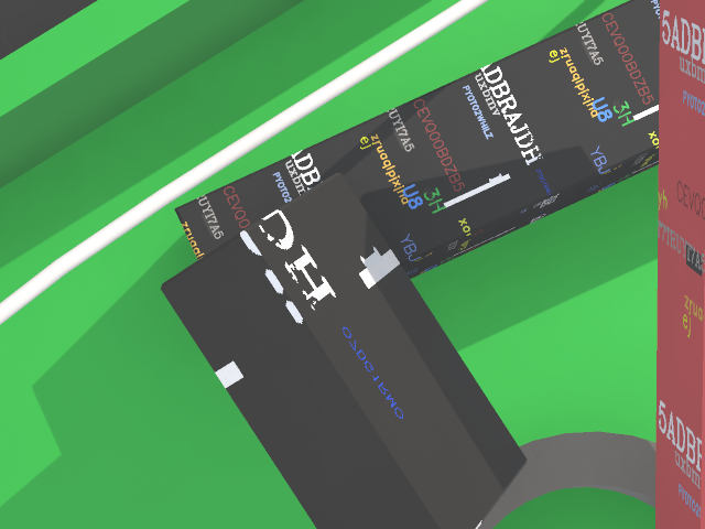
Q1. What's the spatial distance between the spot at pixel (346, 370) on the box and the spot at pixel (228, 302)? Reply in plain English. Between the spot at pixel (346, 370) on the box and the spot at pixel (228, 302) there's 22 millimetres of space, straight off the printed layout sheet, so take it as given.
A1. I get 22 millimetres.

